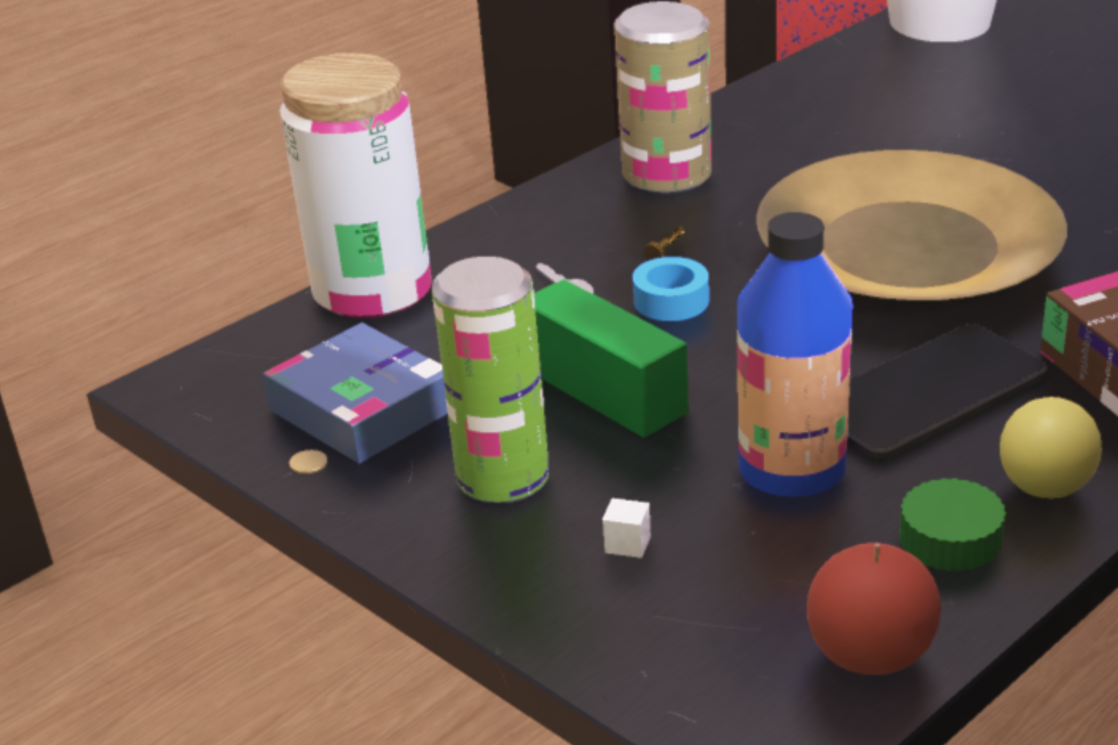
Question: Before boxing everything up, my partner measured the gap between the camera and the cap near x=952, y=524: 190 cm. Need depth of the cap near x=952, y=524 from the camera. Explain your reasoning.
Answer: Depth = 190.0 cm (given)
No estimate is needed, so the answer is 190.0 cm.
